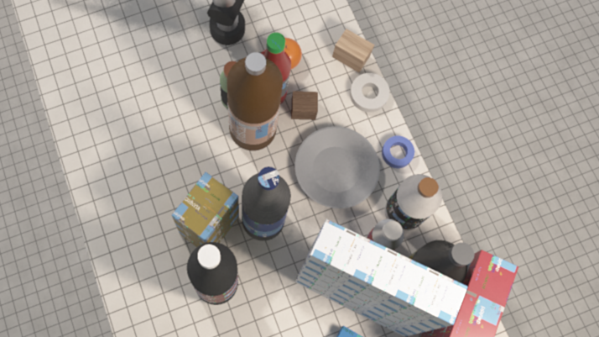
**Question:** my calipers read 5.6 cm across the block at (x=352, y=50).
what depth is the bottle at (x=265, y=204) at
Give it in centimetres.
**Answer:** 95.8cm

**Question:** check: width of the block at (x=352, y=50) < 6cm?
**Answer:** yes

